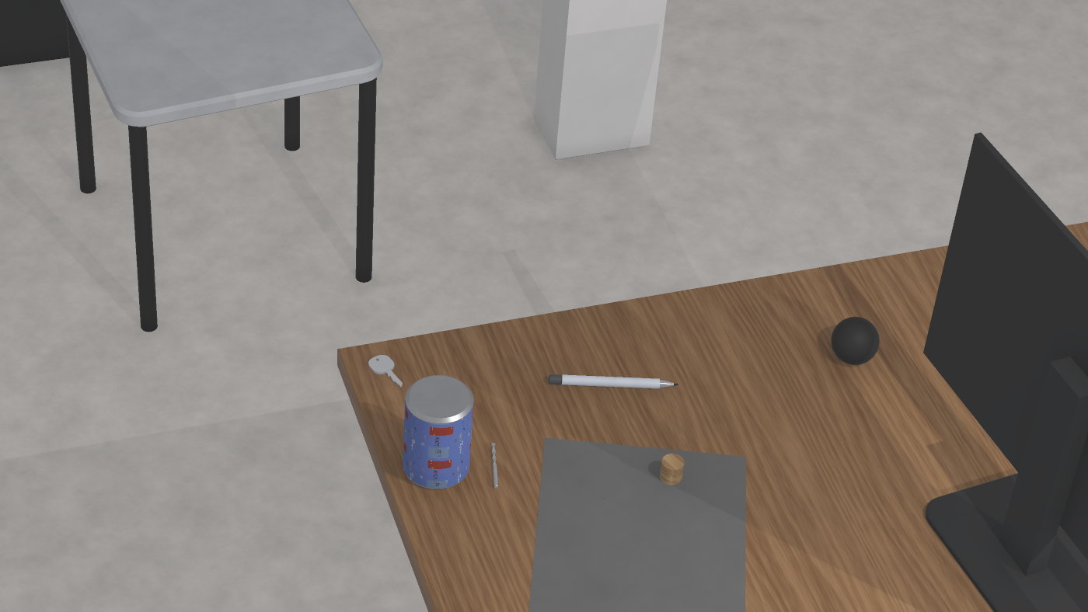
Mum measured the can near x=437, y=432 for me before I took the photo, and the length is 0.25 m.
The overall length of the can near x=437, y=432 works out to 0.25 m.
